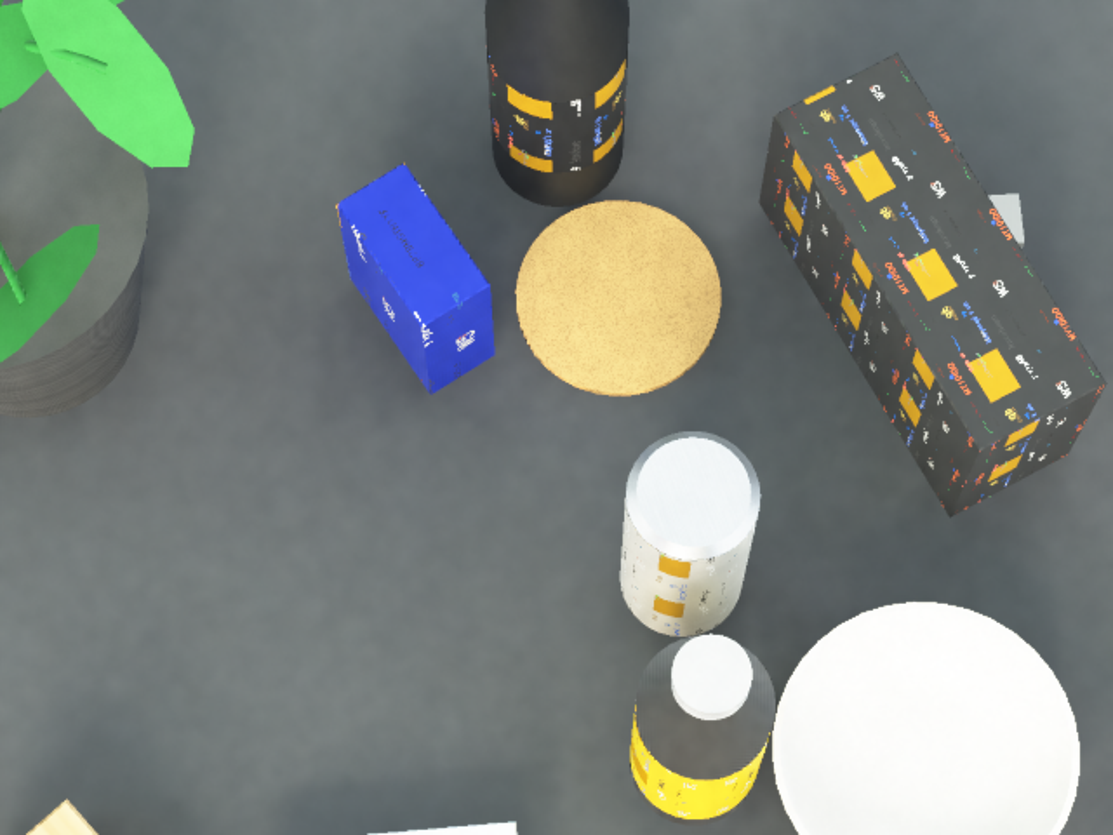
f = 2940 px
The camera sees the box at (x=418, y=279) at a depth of 123.2 cm.
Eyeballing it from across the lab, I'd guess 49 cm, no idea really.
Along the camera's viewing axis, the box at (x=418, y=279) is 123.2 cm out.
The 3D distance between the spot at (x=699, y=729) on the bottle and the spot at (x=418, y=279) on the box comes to 23.8 cm.
